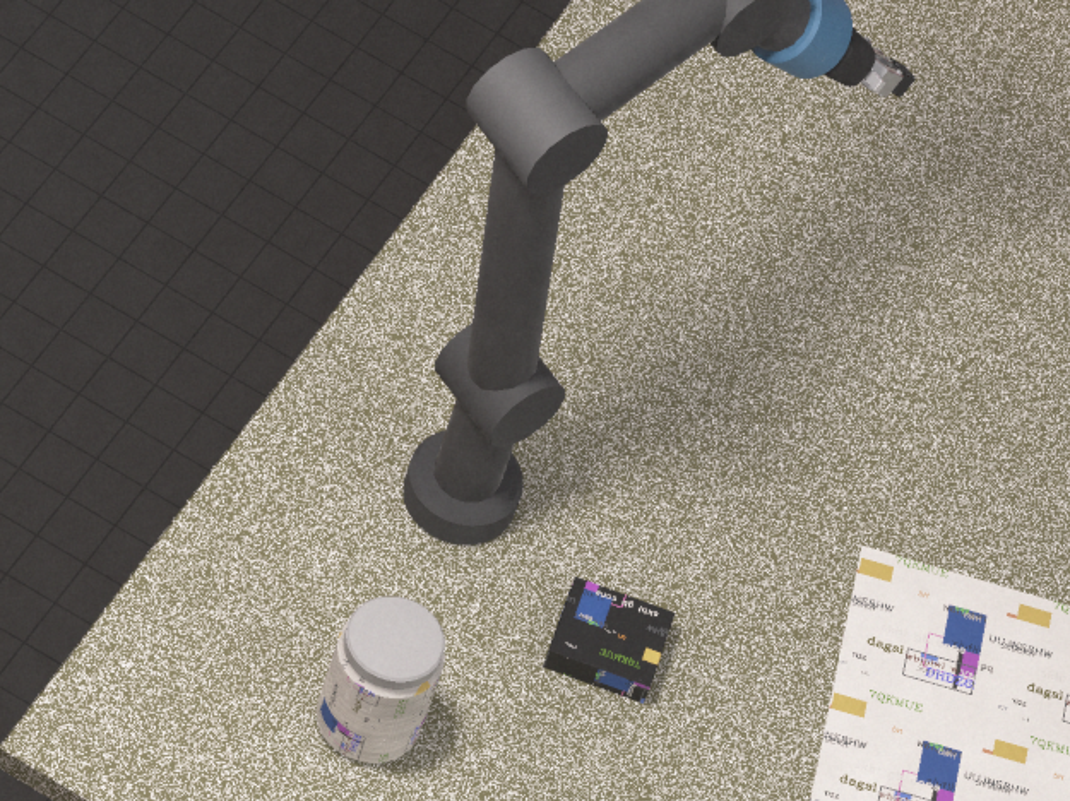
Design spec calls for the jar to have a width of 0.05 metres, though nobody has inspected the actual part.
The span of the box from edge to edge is 0.08 metres.
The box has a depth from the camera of 3.89 metres.
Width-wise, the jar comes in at 0.08 metres.
